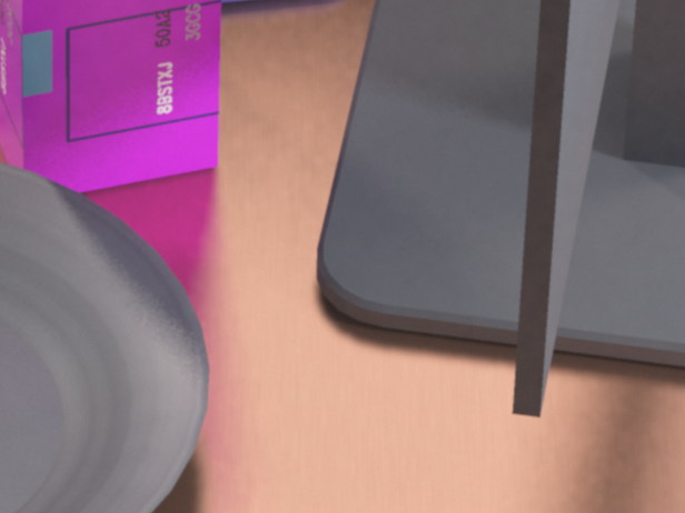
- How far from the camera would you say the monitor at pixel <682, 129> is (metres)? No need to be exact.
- 2 m
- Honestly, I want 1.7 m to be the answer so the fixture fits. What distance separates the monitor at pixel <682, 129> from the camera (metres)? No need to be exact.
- 2 m
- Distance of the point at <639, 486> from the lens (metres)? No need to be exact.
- 1.9 m
